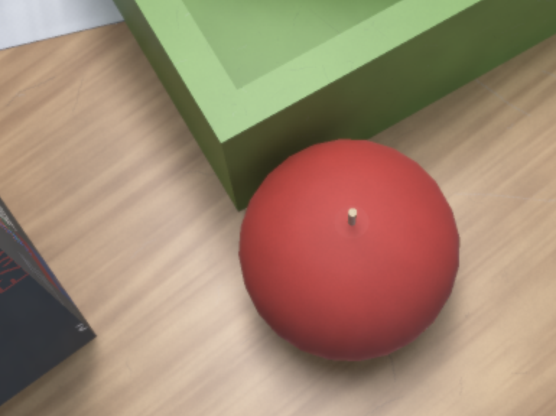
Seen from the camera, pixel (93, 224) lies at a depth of 0.407 meters.
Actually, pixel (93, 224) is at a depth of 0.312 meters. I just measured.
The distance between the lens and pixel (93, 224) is 0.312 meters.
